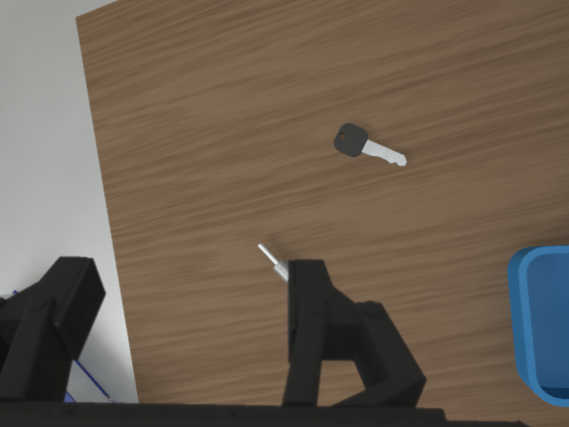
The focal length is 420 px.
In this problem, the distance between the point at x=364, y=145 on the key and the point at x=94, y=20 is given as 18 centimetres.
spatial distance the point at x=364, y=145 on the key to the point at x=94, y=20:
18 centimetres
